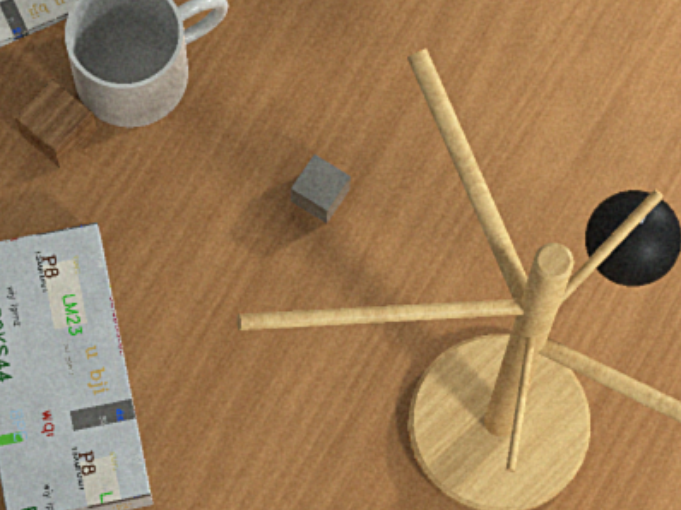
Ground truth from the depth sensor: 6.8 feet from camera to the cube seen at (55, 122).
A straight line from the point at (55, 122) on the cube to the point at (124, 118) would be 0.2 feet long.
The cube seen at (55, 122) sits 6.8 feet from the camera.
